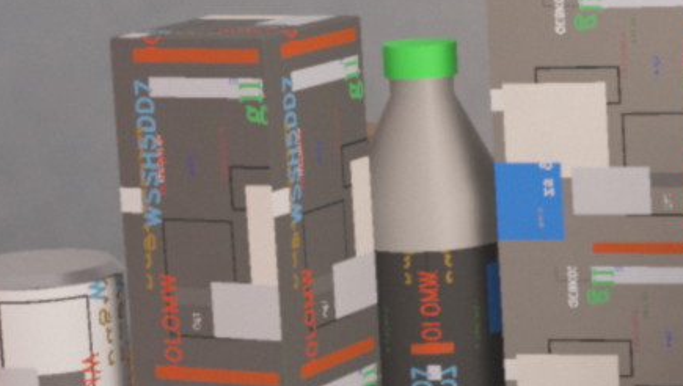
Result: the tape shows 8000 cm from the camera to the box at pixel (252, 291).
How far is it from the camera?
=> 8000 cm can't be right. It looks like about 116.4 cm.
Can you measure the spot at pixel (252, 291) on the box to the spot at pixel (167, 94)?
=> ~8.1 cm
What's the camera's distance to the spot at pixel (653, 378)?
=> ~119.1 cm
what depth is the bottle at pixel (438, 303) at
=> ~122.1 cm
